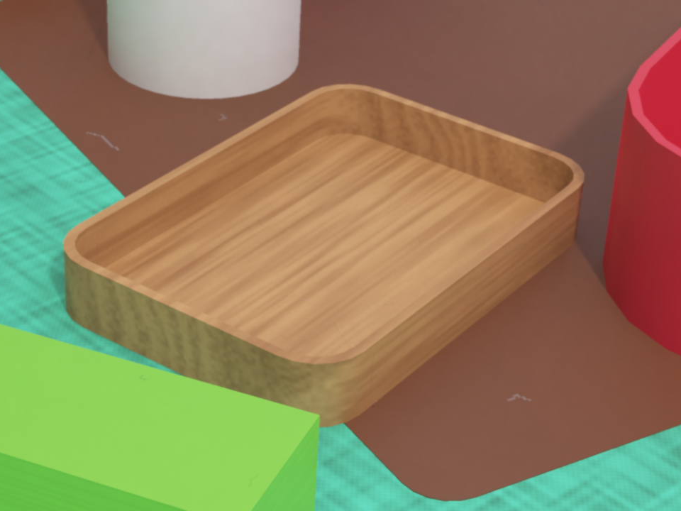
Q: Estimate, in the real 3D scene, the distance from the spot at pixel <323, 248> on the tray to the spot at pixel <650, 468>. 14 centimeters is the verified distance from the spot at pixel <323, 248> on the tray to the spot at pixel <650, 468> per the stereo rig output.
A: 14 centimeters
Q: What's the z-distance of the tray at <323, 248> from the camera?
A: 60 centimeters
